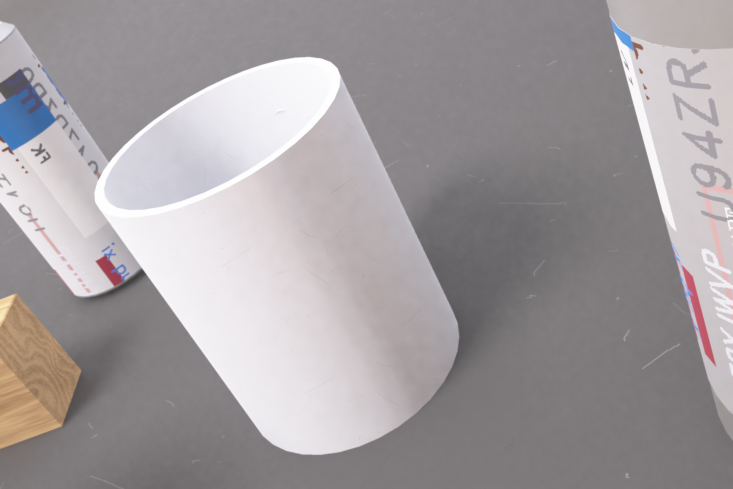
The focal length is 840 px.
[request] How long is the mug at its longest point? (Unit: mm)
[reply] Around 131 millimetres.
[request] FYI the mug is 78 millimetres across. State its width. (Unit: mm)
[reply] 78 millimetres.
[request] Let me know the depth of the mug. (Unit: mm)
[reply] Around 235 millimetres.
